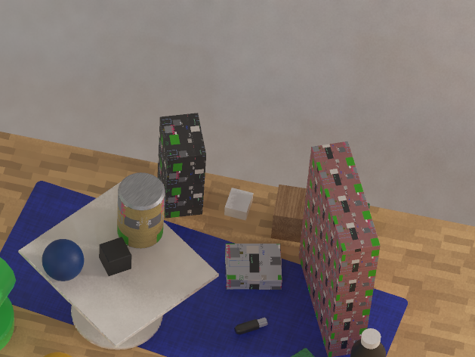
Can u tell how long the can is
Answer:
approx. 12cm
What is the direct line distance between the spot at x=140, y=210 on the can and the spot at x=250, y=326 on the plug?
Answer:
approx. 30cm
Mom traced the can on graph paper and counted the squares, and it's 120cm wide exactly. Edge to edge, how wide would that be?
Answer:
Roughly 7cm. The 120cm figure must have the wrong number or unit.
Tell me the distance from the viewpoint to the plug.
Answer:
approx. 444cm
